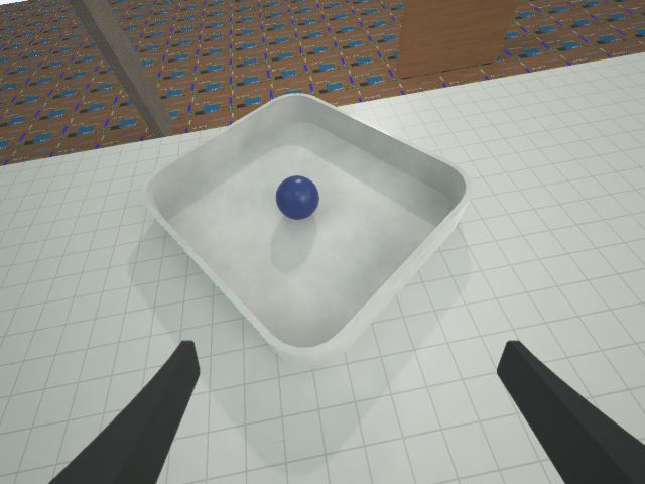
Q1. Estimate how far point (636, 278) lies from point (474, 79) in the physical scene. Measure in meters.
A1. 1.96 m

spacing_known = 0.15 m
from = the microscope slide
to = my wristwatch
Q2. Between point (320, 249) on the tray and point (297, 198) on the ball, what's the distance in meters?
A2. 0.05 m

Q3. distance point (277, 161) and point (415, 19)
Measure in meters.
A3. 1.75 m

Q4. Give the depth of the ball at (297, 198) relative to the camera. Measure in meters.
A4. 0.28 m

